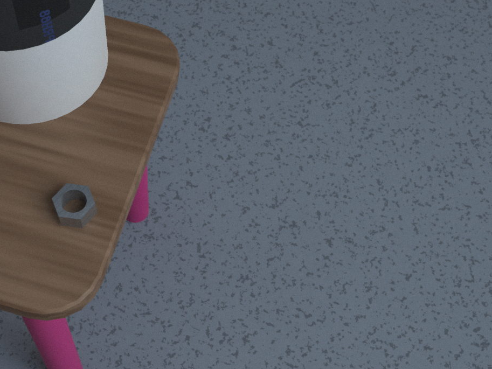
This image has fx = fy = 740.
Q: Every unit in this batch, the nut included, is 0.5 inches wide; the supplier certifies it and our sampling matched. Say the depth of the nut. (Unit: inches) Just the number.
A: 9.7
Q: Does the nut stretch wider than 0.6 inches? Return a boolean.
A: false
